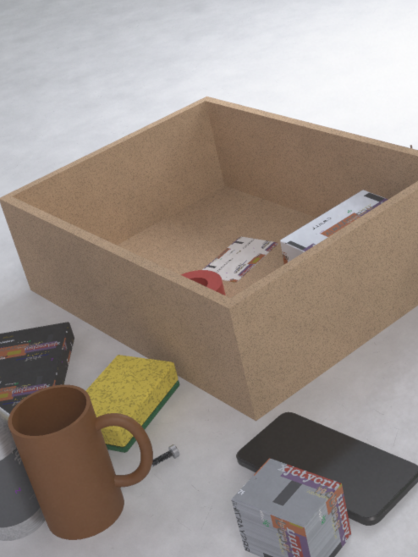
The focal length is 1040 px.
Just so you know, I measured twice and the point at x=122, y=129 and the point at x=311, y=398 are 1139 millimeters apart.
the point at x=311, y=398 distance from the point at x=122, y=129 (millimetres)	1139
